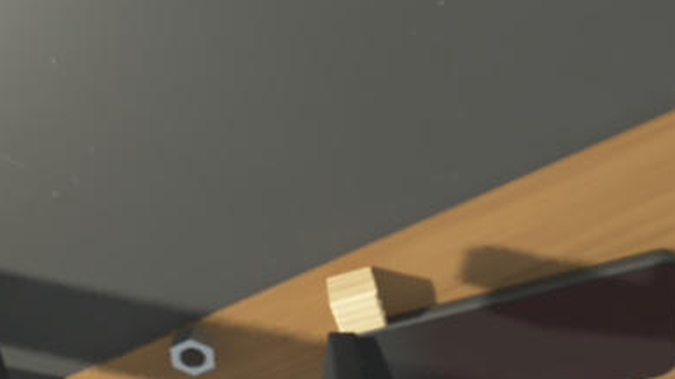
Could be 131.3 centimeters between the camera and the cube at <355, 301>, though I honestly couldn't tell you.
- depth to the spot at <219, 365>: 21.6 centimeters.
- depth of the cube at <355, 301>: 18.4 centimeters.
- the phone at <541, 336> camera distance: 21.3 centimeters.
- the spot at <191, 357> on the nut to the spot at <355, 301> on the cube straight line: 8.7 centimeters.
